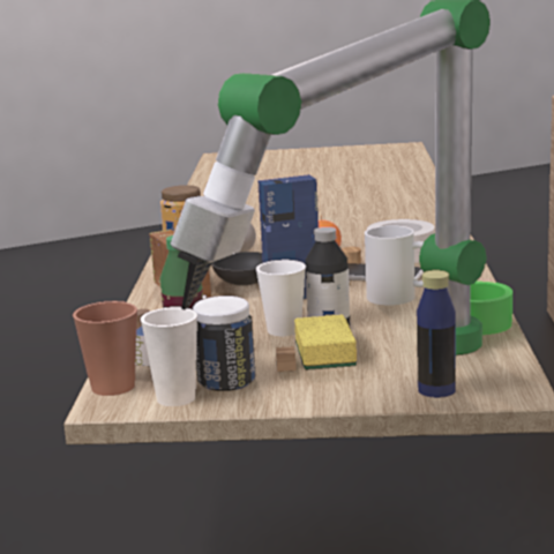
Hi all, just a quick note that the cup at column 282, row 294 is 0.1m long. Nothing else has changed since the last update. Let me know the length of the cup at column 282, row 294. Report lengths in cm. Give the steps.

Physical size = 10.0 cm (your figure)
Answer: 10.0 cm
